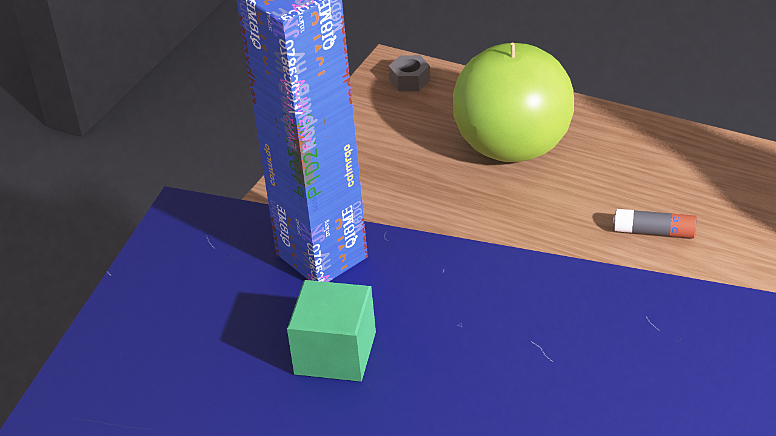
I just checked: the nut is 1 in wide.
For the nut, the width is 1 in.
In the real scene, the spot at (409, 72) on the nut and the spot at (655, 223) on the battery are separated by 8 in, point to point.
